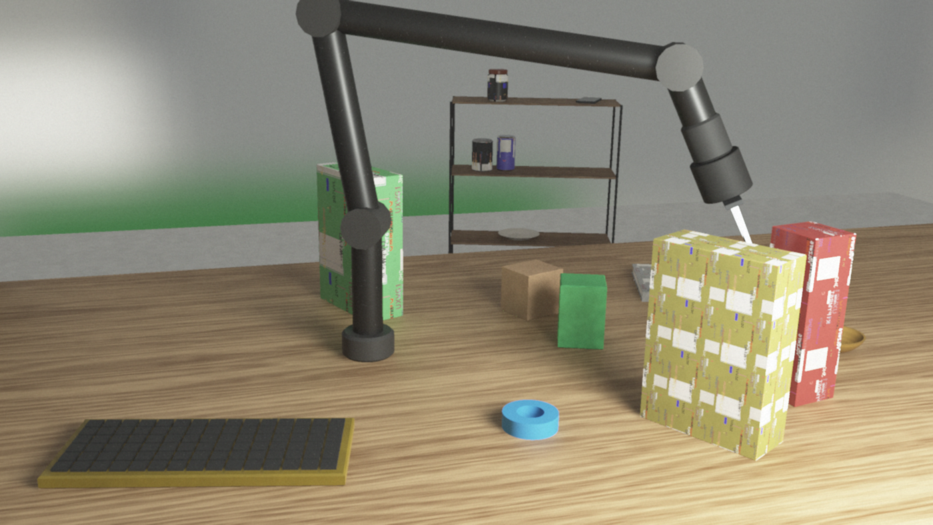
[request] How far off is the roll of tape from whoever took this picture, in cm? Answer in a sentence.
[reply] The camera sees the roll of tape at a depth of 102 cm.
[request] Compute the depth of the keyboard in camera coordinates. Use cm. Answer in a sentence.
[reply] The keyboard has a depth from the camera of 94 cm.
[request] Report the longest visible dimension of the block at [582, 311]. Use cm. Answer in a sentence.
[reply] The true length of the block at [582, 311], not its pixel size, is 10 cm.
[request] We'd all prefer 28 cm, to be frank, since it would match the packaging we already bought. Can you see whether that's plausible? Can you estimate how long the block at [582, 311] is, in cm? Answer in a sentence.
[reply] The overall length of the block at [582, 311] works out to 10 cm.
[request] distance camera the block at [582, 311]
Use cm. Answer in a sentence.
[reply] Relative to the camera, the block at [582, 311] sits at a depth of 126 cm.
